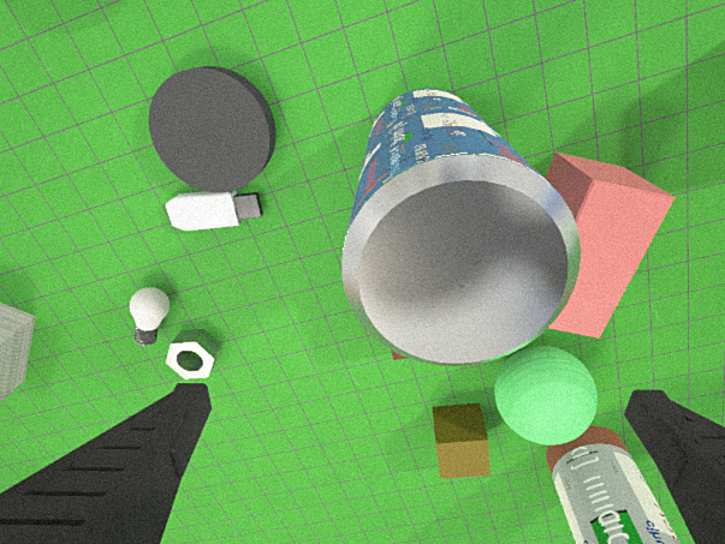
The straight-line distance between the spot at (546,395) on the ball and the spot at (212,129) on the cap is 0.203 m.
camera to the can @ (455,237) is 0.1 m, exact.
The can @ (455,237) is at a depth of 0.1 m.
